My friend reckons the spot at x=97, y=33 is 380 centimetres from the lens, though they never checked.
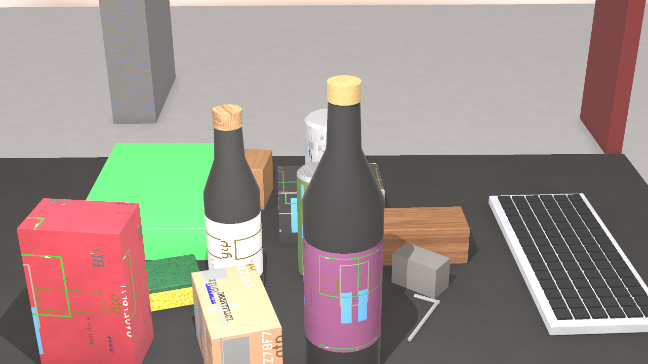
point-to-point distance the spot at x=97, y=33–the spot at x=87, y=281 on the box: 436.8 centimetres
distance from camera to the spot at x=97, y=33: 496.2 centimetres
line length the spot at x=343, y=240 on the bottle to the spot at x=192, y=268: 27.2 centimetres
